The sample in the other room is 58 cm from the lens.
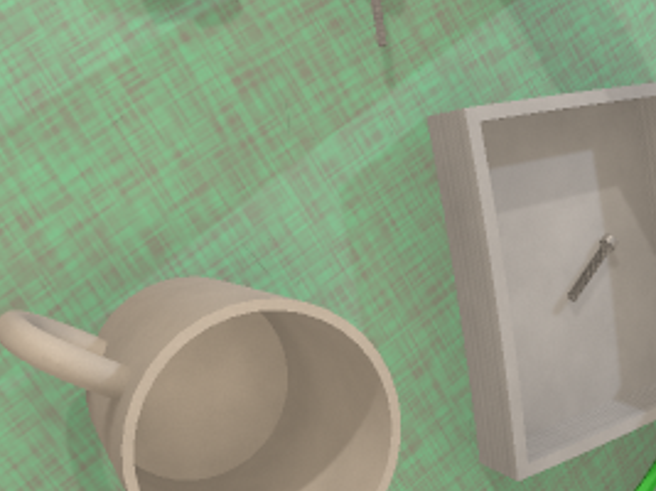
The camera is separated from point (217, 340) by 29 cm.
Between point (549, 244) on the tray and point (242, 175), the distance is 14 cm.
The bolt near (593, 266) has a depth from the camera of 35 cm.
